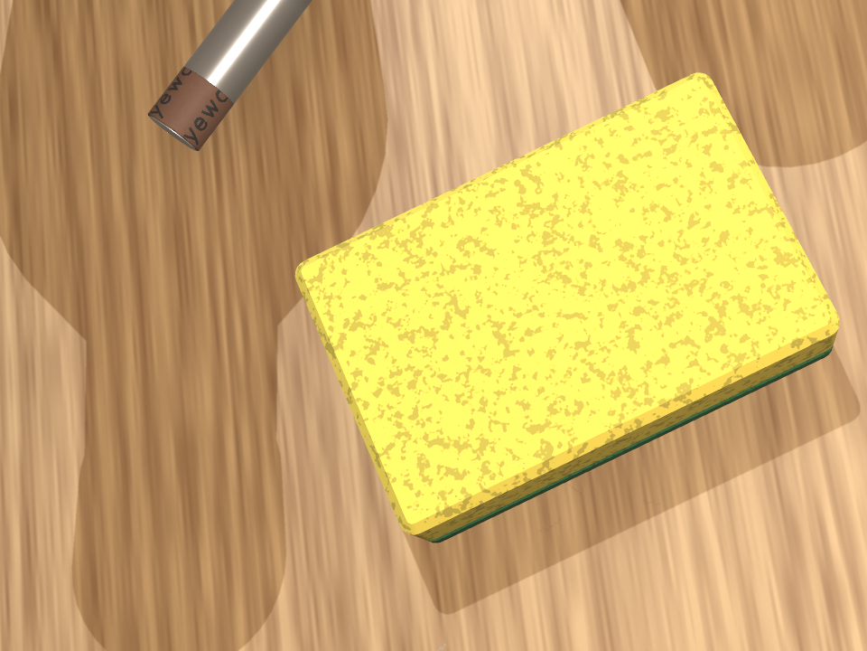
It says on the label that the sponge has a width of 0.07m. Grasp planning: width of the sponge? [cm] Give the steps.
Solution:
True size ≈ 7.0 cm (from the question)
So the width is 7.0 cm.
